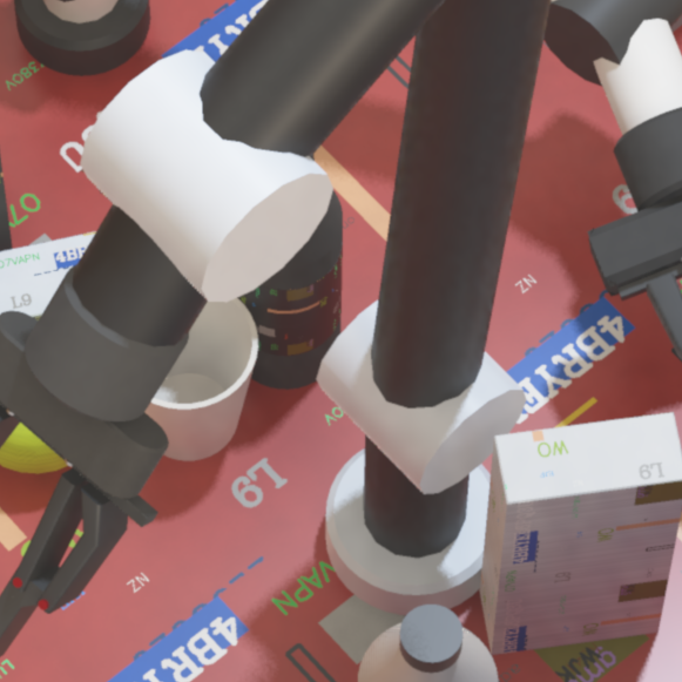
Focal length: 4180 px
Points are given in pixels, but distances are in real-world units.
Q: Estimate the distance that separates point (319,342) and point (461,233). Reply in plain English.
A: Taking depth into account, point (319,342) and point (461,233) are 0.4 m apart.
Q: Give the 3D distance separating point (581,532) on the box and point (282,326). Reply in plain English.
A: As the crow flies, point (581,532) on the box to point (282,326) is 0.2 m.
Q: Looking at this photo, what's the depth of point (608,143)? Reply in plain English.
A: Along the camera's viewing axis, point (608,143) is 2.3 m out.
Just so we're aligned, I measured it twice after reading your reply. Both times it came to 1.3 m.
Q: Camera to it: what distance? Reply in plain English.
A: In camera coordinates, point (608,143) has a depth of 1.3 m.
